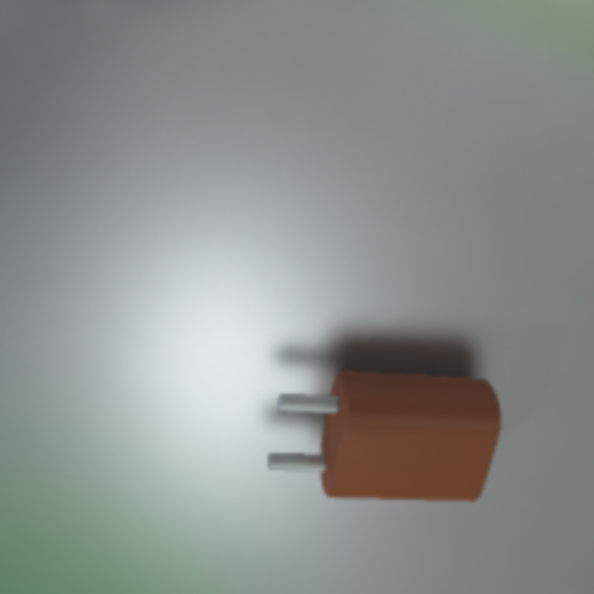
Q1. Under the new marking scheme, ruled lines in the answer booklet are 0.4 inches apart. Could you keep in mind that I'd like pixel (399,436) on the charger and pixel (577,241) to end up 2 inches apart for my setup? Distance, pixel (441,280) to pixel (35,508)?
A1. Straight line: 4.9 inches.

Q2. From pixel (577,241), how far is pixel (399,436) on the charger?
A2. I'd say 2.6 inches.

